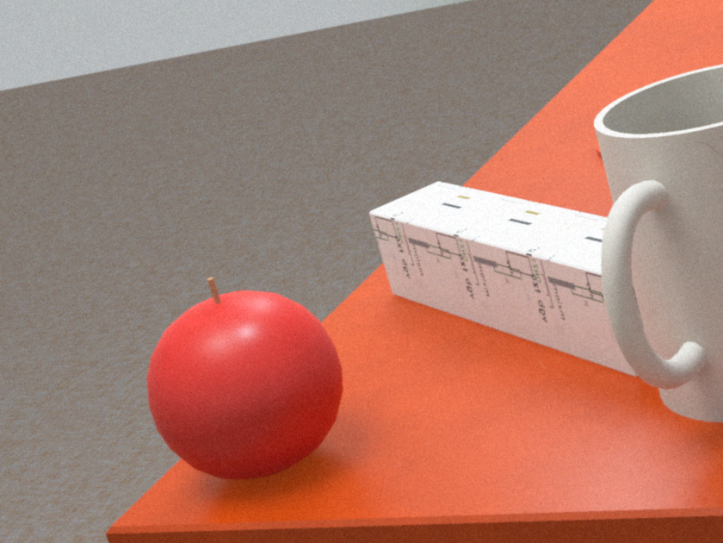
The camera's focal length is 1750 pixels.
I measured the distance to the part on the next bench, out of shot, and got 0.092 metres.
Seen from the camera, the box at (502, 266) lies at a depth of 0.732 metres.
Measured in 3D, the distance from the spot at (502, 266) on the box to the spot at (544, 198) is 0.193 metres.
